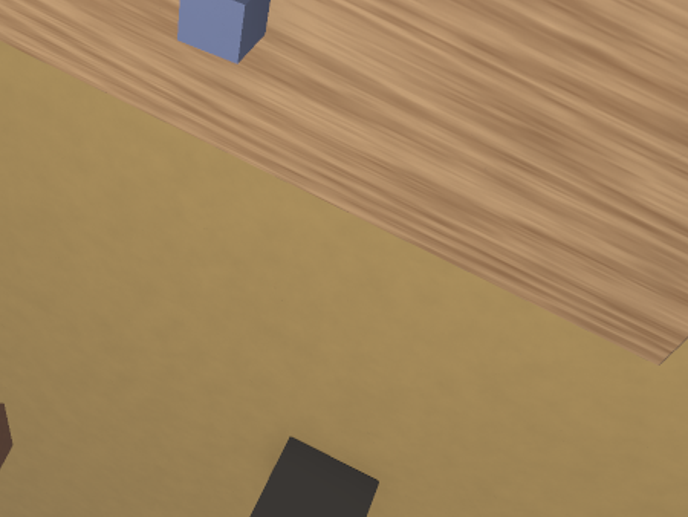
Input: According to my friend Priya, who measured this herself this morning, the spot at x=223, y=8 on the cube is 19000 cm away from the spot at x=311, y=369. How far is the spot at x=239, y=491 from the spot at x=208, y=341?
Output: 60 cm
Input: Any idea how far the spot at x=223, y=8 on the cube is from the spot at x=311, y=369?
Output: I think there's been a mix-up: it looks like 136 cm, not 19000 cm.
